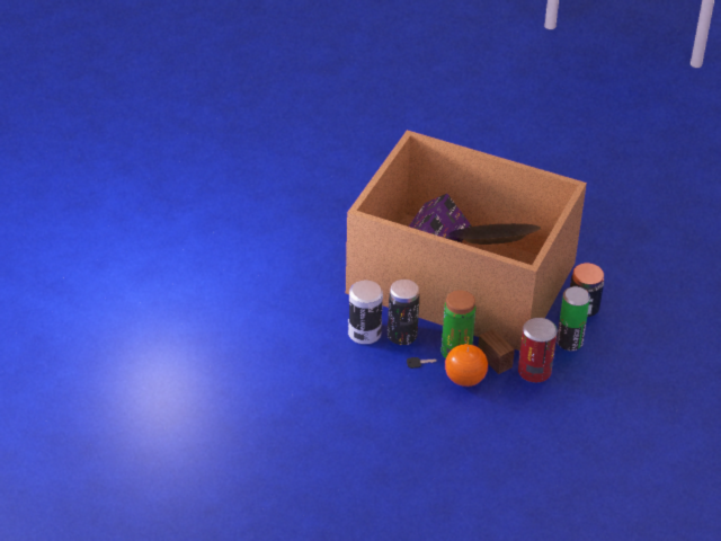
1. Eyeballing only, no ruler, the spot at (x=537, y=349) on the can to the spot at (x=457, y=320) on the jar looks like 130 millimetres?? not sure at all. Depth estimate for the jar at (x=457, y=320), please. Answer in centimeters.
around 327cm
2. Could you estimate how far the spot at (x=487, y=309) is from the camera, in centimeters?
around 335cm
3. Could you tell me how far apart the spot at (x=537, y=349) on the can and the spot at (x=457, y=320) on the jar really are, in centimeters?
around 16cm
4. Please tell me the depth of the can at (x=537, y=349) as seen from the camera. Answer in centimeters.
around 325cm
